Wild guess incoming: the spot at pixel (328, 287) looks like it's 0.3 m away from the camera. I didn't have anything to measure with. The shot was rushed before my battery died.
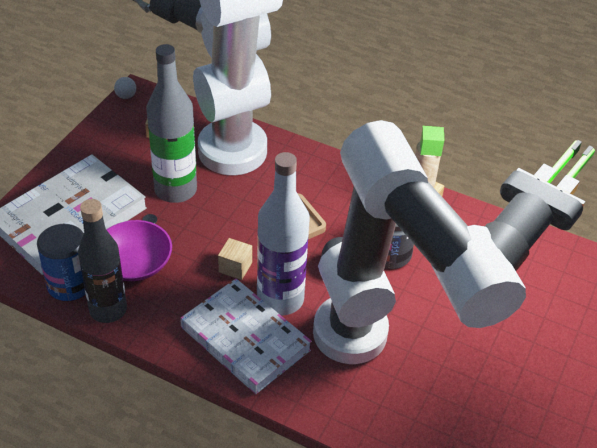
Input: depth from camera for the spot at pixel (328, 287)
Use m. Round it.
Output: 1.4 m
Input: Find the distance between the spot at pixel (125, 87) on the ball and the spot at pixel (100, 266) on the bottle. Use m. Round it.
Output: 0.6 m
